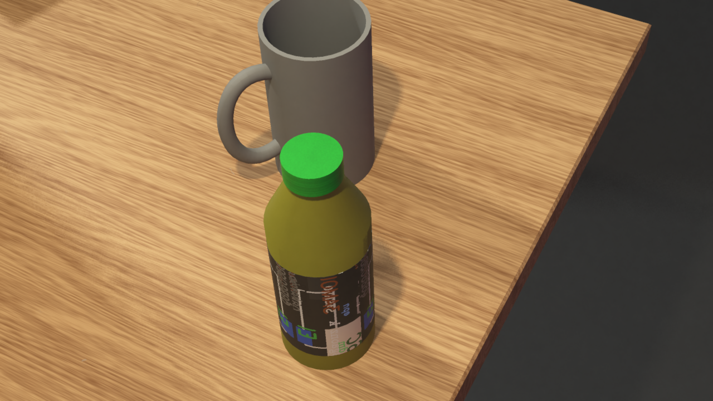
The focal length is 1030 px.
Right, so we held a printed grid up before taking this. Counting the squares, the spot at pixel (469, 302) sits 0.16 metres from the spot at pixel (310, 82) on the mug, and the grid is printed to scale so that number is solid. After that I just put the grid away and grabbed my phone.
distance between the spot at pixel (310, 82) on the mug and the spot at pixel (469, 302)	0.16 metres
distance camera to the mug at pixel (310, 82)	0.59 metres
